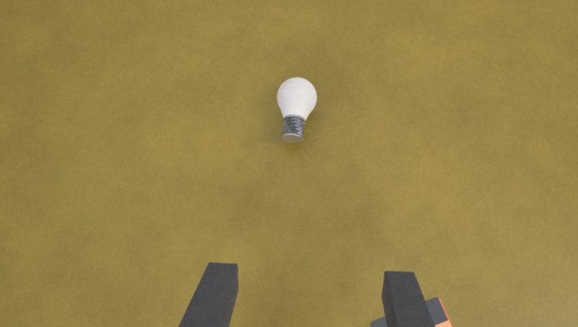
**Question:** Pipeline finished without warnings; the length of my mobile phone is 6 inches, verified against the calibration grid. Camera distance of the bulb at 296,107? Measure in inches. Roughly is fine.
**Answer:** 14 inches.

